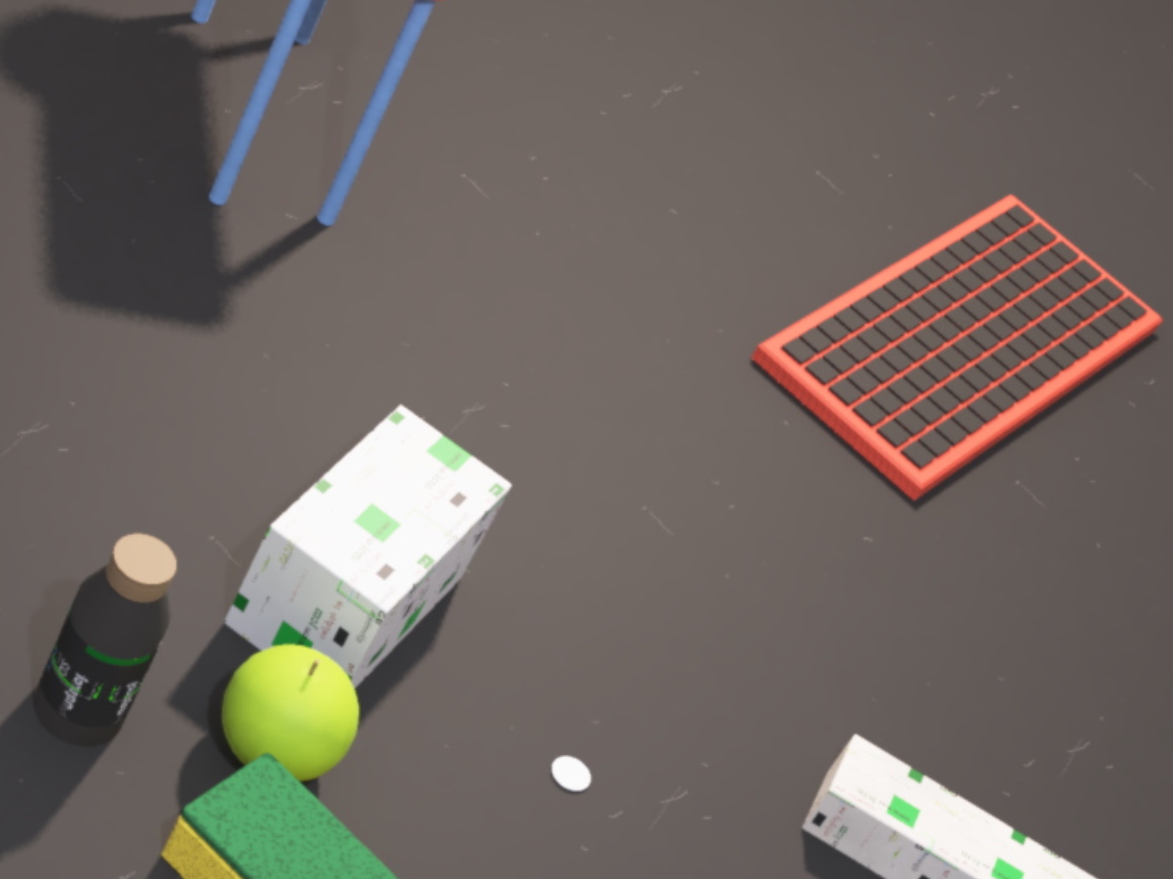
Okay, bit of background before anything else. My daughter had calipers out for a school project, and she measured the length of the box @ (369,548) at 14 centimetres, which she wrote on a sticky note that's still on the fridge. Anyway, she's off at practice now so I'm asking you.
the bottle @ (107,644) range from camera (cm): 140
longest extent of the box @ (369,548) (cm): 14
